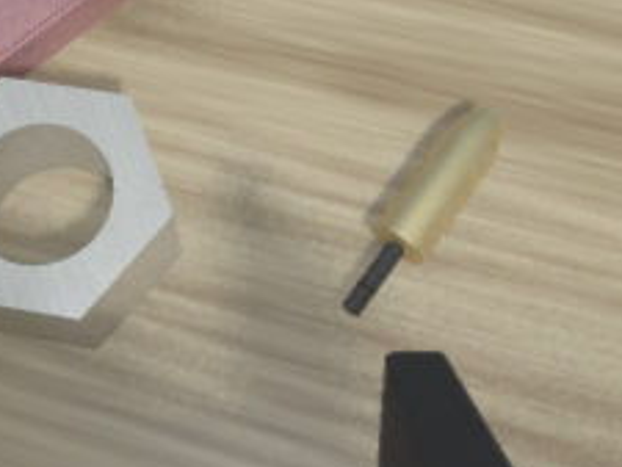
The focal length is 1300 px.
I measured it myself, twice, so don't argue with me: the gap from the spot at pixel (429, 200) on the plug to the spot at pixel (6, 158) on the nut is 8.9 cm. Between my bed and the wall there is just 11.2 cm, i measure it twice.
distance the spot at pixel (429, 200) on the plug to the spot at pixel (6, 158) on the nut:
8.9 cm
